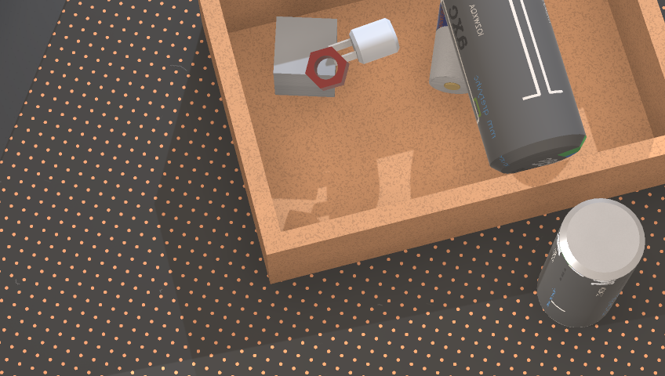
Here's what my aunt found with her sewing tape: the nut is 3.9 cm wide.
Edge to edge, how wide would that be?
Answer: 3.9 cm
